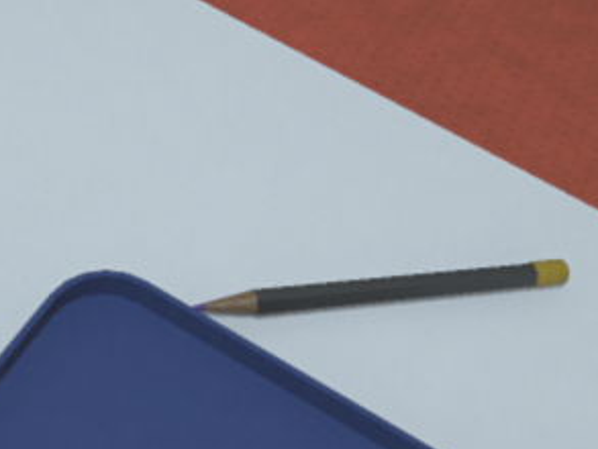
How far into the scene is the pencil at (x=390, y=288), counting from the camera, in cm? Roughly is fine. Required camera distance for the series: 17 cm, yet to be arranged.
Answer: about 31 cm
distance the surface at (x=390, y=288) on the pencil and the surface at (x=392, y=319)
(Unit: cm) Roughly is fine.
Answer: about 1 cm
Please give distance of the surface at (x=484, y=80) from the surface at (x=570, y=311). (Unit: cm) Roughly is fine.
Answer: about 120 cm
